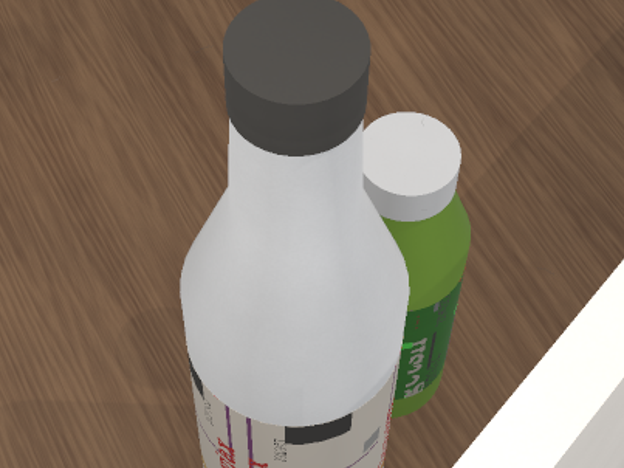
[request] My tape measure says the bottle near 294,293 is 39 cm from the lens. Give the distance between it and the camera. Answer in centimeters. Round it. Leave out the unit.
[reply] 39
